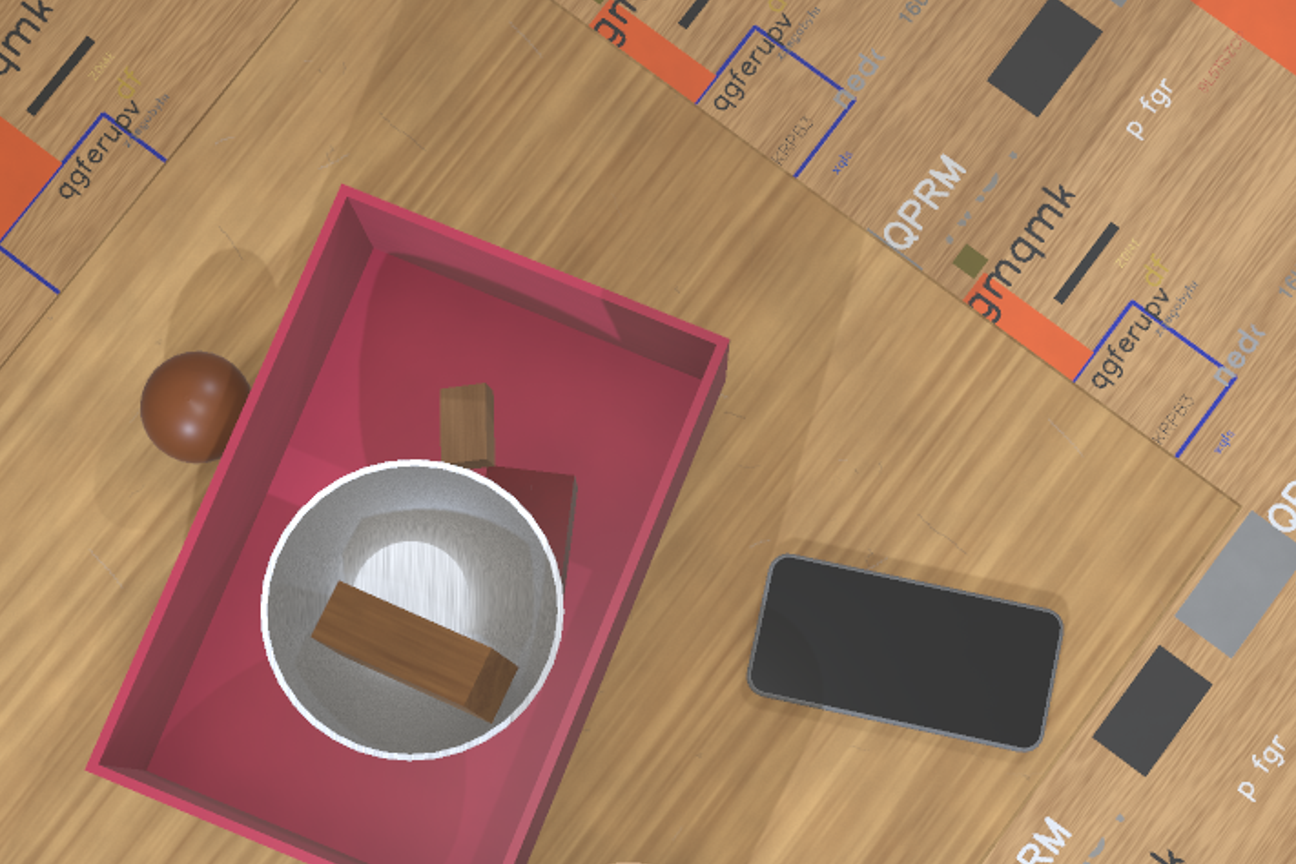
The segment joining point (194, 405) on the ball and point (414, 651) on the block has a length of 0.6 ft.
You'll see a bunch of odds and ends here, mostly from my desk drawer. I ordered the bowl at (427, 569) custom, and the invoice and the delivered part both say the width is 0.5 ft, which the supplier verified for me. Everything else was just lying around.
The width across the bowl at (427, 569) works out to 0.5 ft.
